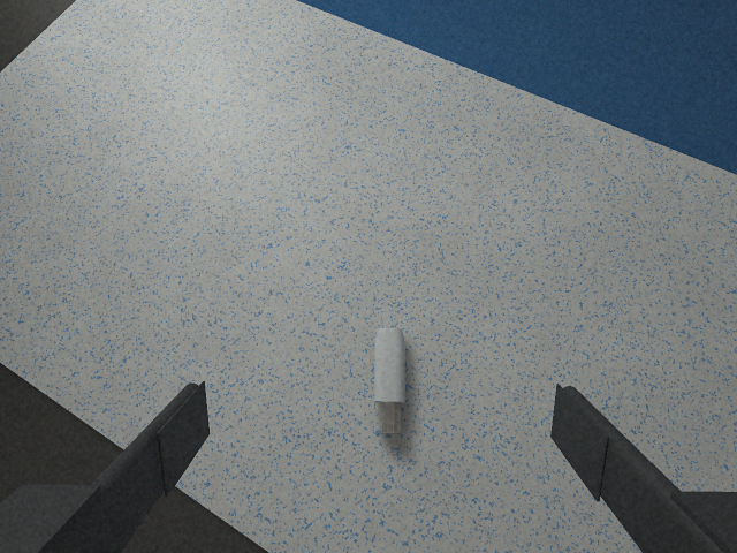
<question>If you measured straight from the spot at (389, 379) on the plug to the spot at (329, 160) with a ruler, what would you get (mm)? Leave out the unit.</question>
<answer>146</answer>
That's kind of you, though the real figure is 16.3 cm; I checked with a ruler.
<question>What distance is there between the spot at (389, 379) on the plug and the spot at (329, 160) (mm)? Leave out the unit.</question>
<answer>163</answer>
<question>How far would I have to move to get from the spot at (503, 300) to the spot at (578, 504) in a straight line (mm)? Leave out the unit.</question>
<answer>119</answer>
